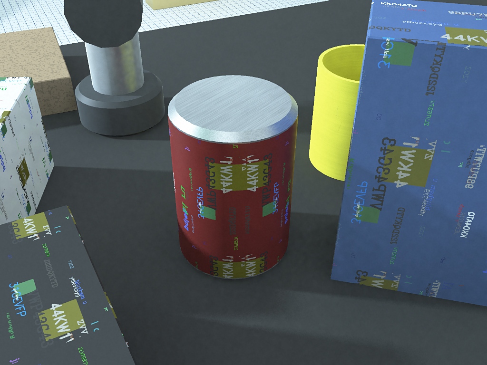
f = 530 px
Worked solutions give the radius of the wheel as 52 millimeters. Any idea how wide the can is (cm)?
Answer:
7
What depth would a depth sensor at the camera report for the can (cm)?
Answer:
28.3
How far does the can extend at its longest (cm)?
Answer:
12.6
